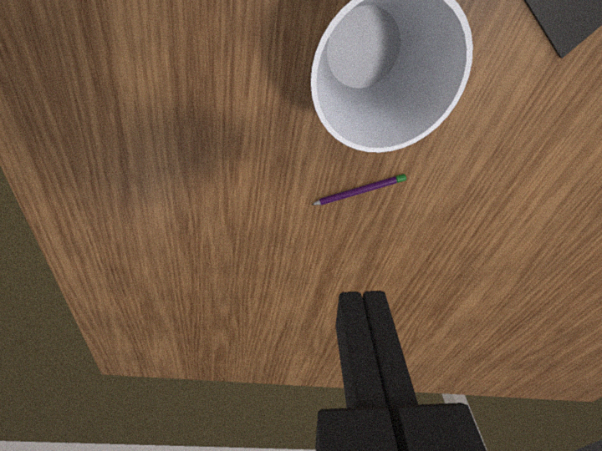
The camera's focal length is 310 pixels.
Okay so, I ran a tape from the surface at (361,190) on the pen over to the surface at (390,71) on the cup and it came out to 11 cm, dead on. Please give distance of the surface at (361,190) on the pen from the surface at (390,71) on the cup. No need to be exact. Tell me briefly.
No need to estimate: it's 11 cm.

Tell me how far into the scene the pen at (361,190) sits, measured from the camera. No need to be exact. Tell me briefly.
The depth is 31 cm.

